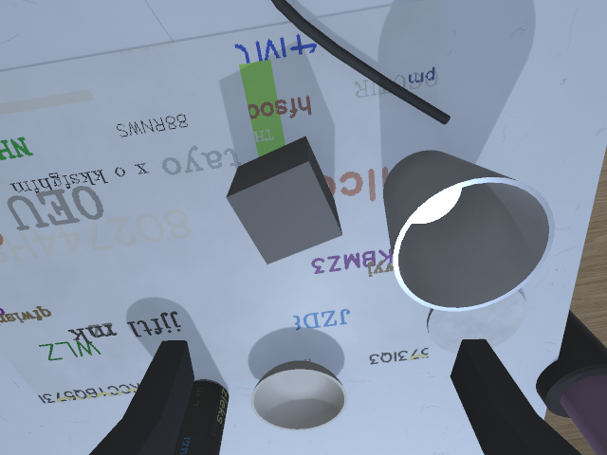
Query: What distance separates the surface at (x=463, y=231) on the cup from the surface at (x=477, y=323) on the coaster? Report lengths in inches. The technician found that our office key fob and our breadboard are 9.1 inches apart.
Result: About 5.3 inches
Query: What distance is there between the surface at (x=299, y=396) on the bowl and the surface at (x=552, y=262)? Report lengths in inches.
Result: About 11.4 inches
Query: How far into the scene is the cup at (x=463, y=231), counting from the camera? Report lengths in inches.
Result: About 10.8 inches
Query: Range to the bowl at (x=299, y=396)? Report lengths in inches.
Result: About 15.9 inches
